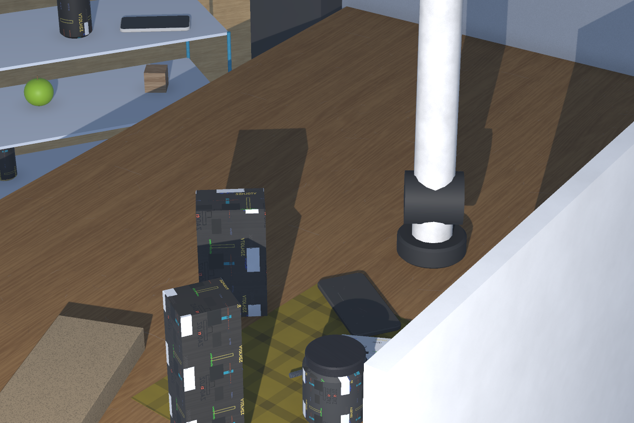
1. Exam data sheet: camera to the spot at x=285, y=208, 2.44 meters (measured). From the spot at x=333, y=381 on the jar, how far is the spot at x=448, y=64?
0.54 meters
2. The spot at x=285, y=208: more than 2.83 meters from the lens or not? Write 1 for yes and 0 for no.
0
